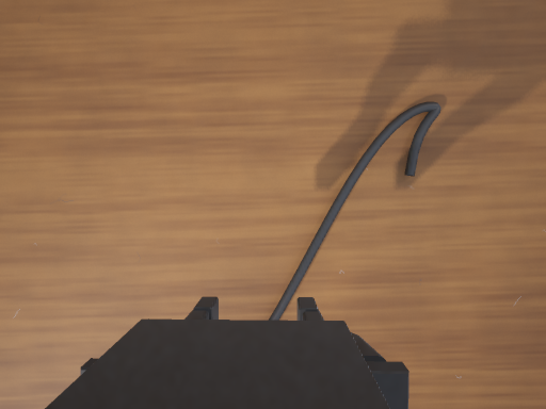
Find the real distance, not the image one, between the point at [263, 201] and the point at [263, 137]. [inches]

1.7 inches

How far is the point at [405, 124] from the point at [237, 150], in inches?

4.5 inches

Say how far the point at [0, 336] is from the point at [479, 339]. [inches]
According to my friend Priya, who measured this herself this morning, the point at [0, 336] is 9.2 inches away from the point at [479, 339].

9.2 inches

